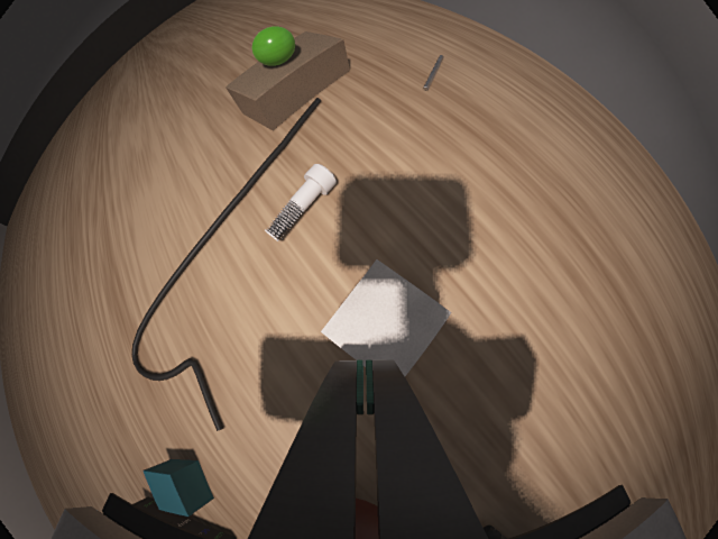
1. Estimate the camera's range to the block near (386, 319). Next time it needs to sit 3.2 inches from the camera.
~3.5 inches
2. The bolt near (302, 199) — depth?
~5.1 inches
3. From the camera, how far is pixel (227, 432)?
~4.6 inches
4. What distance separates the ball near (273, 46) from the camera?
~4.6 inches
